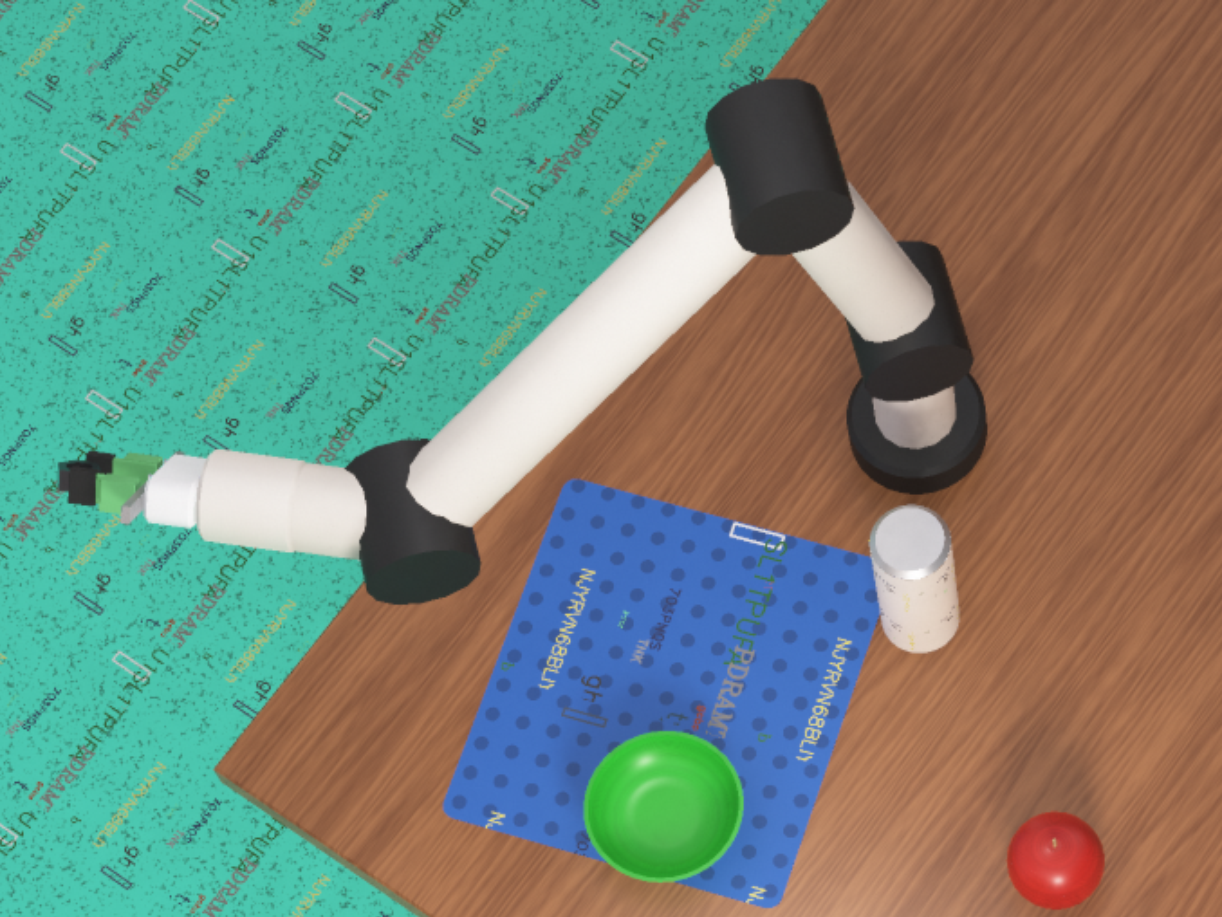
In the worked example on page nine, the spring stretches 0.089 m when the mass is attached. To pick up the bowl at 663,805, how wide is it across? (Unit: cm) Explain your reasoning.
Depth ≈ 261.5 cm
Edges: (583, 806), (742, 806)
Size in pixels = 742 − 583 = 159 px
Focal length ≈ 3930 px
Real size = depth × size in pixels / focal length = 261.5 × 159 / 3930 = 10.6 cm
